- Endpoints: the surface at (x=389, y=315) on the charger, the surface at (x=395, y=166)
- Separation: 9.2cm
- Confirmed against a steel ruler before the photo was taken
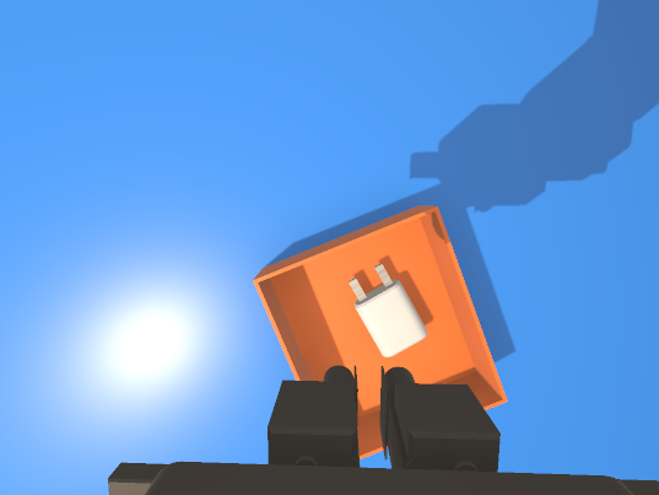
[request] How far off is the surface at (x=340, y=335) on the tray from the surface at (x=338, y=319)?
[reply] About 1.1cm
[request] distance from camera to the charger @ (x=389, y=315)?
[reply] About 22.7cm
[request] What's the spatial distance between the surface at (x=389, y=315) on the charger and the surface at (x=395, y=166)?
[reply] 9.2cm
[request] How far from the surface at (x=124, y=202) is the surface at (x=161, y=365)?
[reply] About 10.7cm
